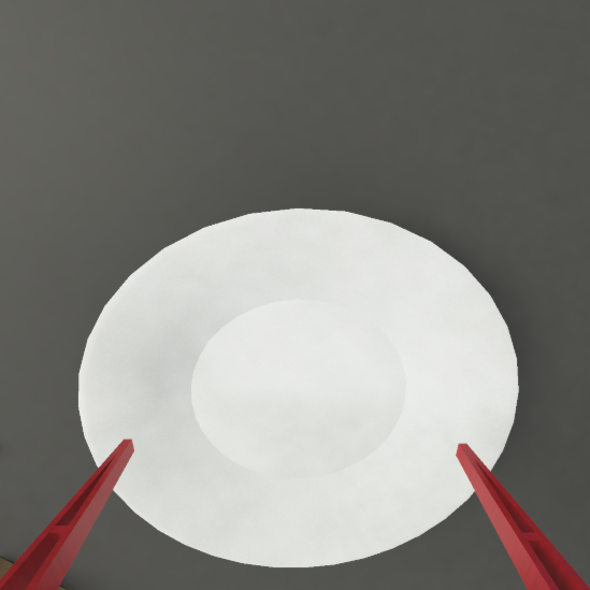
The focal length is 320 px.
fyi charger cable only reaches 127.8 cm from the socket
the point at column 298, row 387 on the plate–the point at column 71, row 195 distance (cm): 11.7
